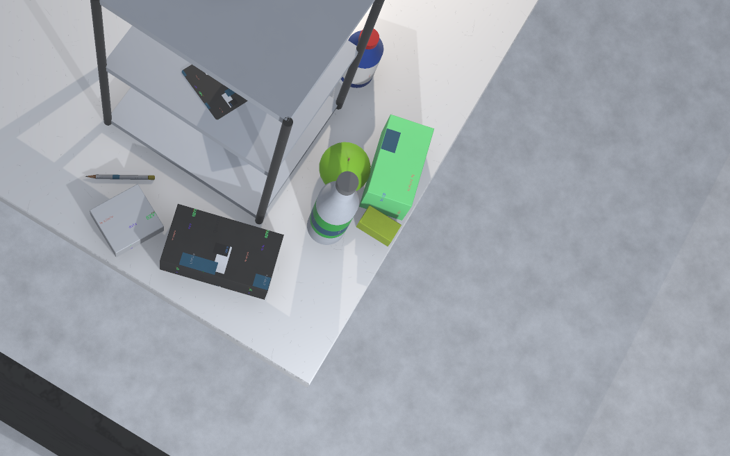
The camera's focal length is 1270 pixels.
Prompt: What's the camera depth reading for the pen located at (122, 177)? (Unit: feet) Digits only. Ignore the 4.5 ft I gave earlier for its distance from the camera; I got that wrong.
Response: 6.3

